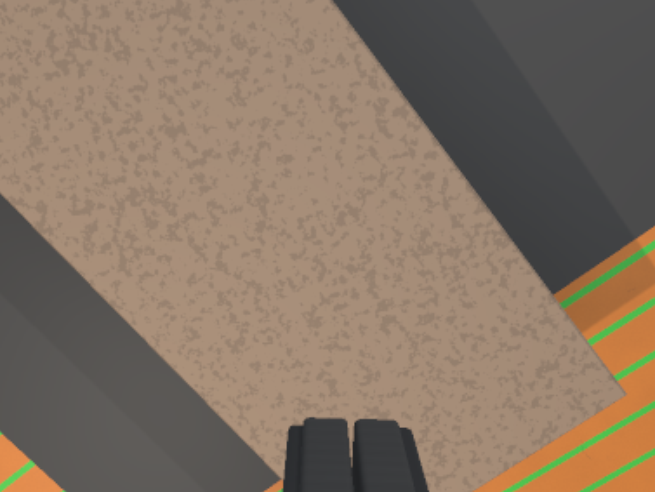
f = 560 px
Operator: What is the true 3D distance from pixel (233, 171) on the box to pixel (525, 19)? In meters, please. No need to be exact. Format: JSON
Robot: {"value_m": 0.12}
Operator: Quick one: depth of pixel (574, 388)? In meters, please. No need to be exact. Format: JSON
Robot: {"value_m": 0.18}
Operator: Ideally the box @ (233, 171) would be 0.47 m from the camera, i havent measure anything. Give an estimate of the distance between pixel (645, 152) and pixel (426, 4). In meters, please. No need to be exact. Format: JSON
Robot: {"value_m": 0.1}
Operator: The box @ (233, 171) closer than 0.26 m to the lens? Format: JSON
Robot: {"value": true}
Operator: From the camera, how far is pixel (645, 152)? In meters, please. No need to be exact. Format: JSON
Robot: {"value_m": 0.21}
